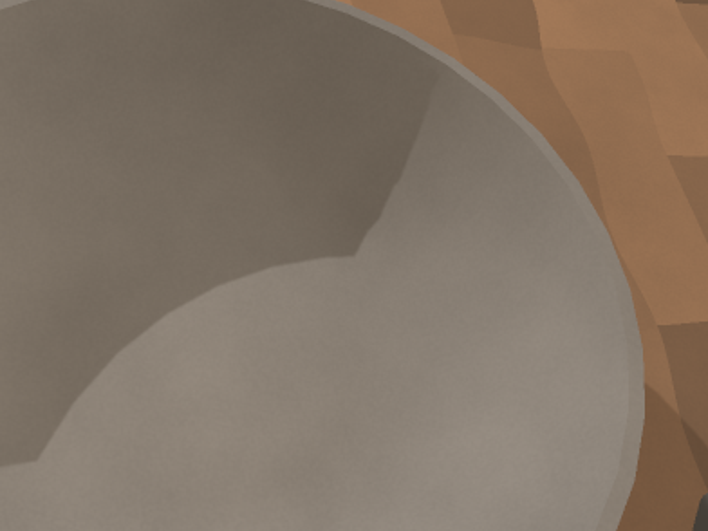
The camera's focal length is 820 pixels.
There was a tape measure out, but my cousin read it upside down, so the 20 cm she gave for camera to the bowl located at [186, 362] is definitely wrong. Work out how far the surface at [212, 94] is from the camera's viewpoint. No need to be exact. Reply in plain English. About 18 cm.
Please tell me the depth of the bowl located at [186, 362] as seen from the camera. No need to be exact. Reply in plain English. That's 16 cm.
